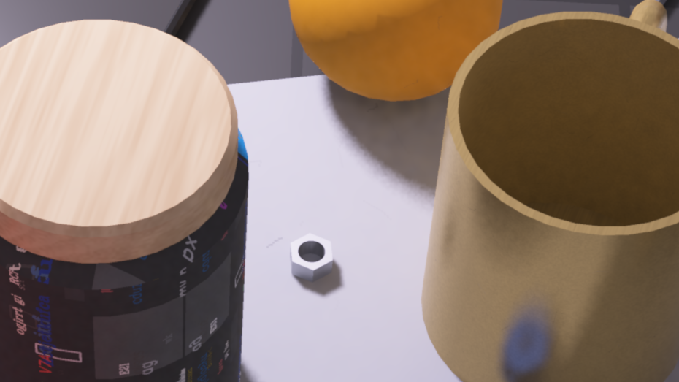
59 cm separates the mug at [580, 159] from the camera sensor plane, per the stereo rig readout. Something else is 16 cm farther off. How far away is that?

75 cm

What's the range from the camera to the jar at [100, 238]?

roughly 47.3 cm

